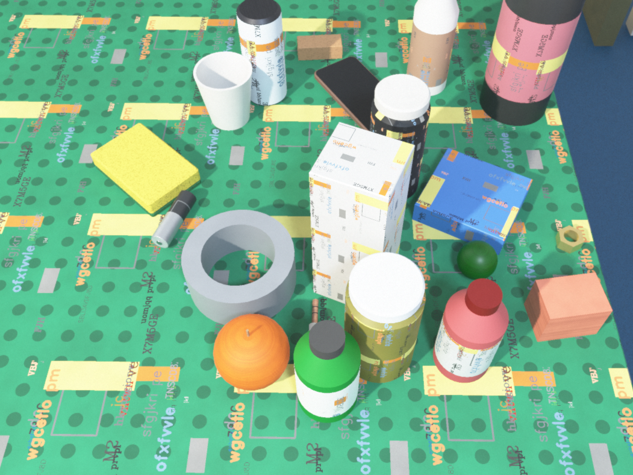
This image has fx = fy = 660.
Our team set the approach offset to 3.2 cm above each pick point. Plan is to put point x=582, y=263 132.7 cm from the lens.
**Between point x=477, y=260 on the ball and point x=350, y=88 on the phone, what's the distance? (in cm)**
32.3 centimetres

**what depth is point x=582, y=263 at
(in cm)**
71.9 centimetres

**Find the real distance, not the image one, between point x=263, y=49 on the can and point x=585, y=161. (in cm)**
132.9 centimetres

